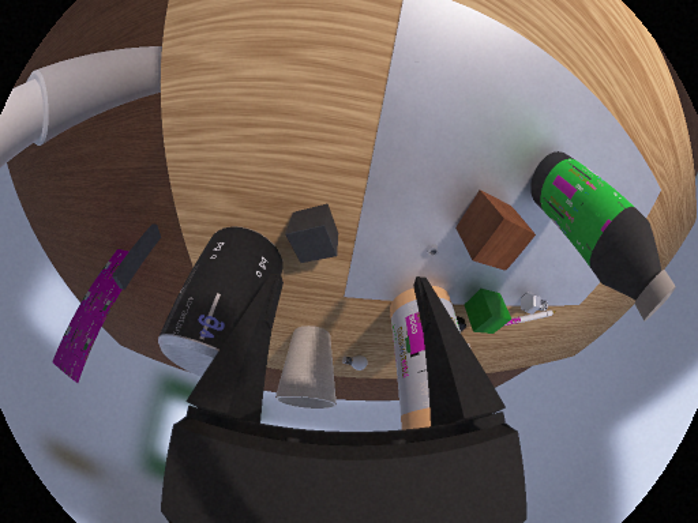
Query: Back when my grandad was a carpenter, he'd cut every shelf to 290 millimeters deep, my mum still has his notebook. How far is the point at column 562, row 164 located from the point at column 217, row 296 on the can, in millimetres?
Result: 256 millimeters
